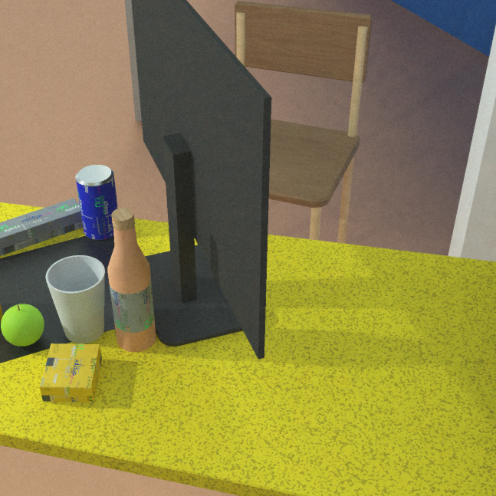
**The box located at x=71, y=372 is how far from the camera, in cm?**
110.8 cm

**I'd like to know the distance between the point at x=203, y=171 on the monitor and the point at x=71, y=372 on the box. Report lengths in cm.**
33.8 cm

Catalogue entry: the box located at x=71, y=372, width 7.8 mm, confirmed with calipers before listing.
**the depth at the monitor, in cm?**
103.8 cm

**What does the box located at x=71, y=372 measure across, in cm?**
About 7.8 cm, going by the photo. Is 7.8 mm a typo?

